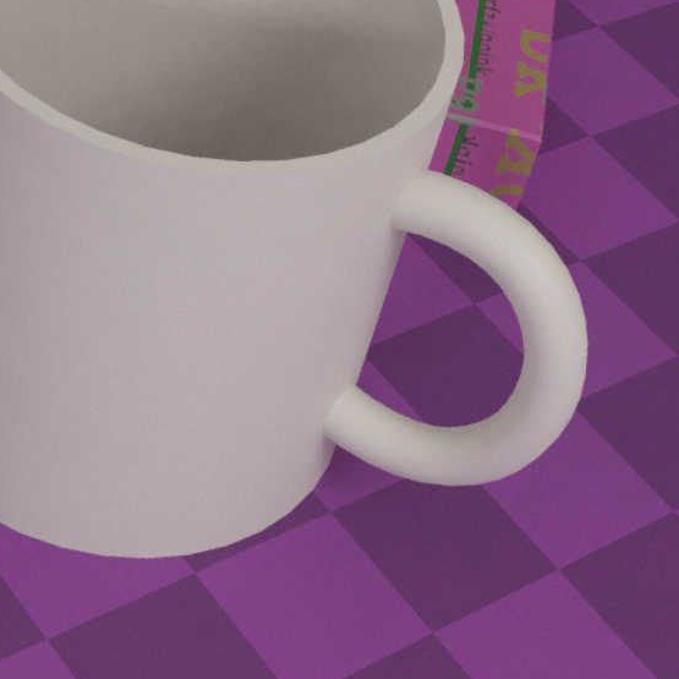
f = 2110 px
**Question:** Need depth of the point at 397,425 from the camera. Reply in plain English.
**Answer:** The depth of the point at 397,425 is 356 mm.

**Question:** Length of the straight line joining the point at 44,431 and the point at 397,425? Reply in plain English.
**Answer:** As the crow flies, the point at 44,431 to the point at 397,425 is 60 mm.

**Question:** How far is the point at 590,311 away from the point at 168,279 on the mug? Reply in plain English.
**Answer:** From the point at 168,279 on the mug to the point at 590,311 it is 139 mm.

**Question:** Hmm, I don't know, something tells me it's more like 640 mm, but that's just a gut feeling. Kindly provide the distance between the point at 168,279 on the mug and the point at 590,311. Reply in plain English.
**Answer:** The 3D distance between the point at 168,279 on the mug and the point at 590,311 comes to 139 mm.

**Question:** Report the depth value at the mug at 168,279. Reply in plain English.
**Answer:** The z-distance from the camera to the mug at 168,279 is 310 mm.

